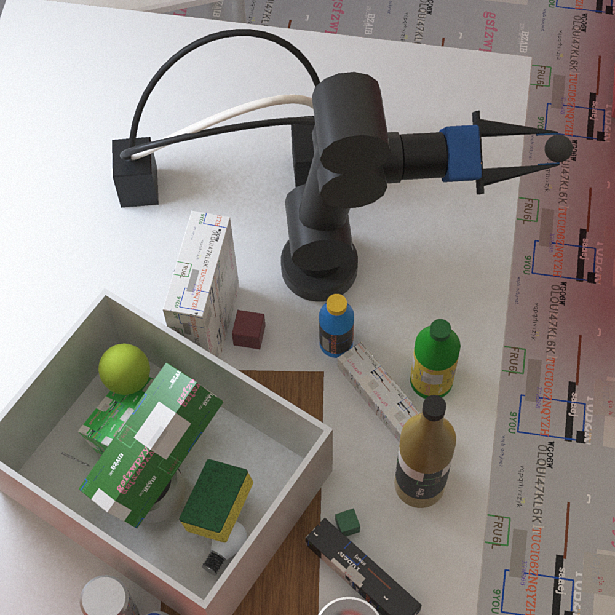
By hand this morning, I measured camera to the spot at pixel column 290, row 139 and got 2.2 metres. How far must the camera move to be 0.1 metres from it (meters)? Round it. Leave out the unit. 2.1
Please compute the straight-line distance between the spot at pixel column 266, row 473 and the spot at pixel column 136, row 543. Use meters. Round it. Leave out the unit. 0.2
